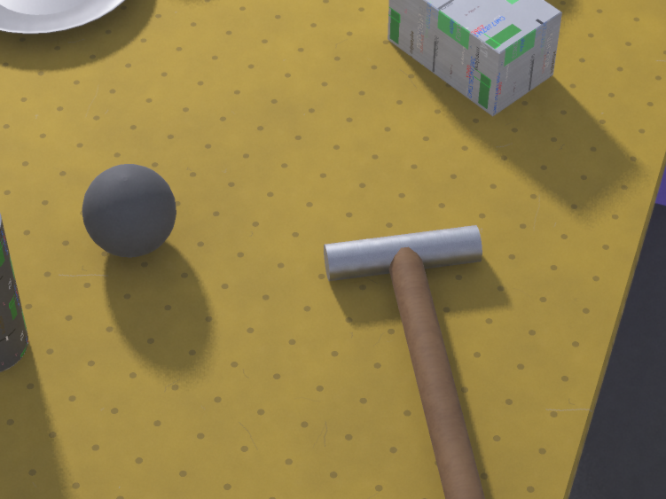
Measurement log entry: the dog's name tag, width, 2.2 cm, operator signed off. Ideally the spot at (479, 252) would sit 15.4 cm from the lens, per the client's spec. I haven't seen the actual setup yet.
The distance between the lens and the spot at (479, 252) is 118.9 cm.
